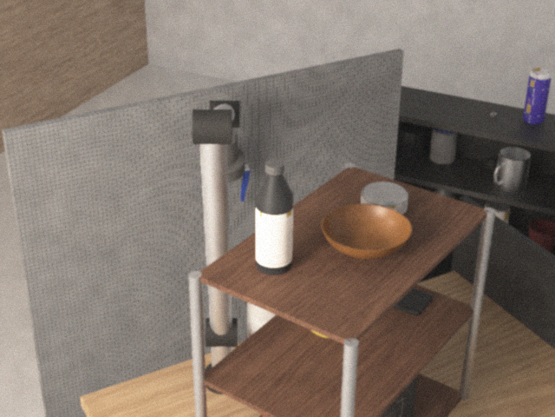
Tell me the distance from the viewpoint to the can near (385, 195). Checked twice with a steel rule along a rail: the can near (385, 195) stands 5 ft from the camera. 5 ft
